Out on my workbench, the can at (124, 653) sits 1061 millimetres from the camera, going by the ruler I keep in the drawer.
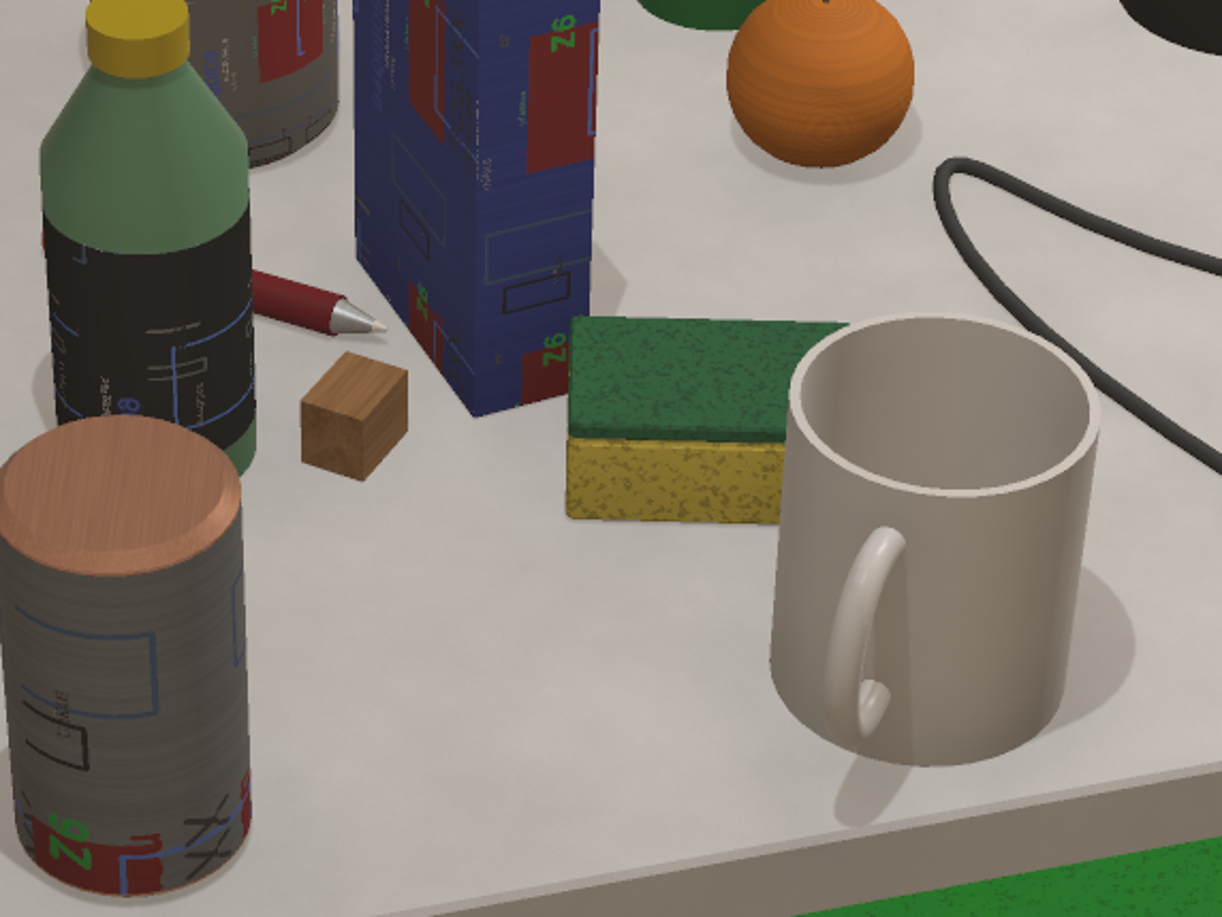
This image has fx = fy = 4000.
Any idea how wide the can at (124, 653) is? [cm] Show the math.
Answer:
Depth = 106.1 cm (your figure)
Edges: (3, 662), (244, 650)
Size in pixels = √((244 − 3)² + (662 − 650)²) = 241 px
Actual size = depth × size in pixels / focal length = 106.1 × 241 / 4000 = 6.4 cm
